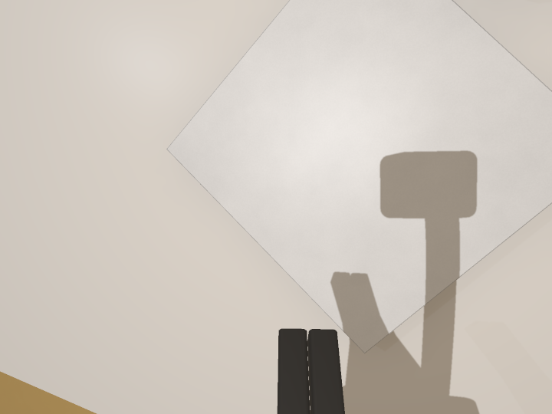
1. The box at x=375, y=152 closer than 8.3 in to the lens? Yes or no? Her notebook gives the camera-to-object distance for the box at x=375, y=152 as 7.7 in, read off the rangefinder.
Yes
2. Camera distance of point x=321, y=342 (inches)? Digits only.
4.3
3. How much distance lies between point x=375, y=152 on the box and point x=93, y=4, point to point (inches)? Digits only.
8
